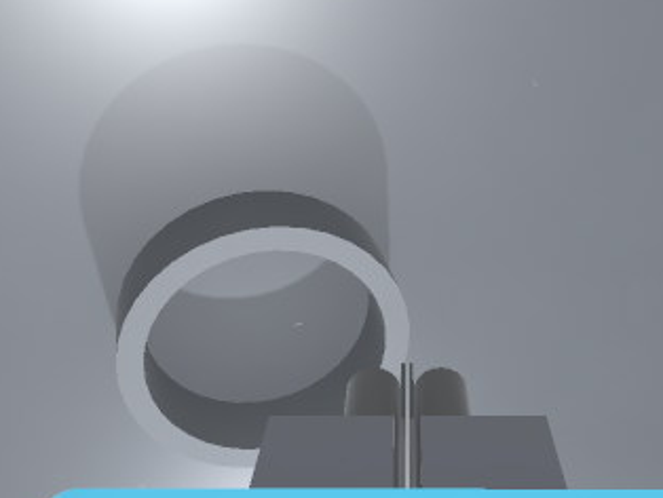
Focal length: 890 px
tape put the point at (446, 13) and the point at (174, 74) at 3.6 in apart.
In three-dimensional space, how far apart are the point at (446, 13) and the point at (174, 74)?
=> 3.6 in
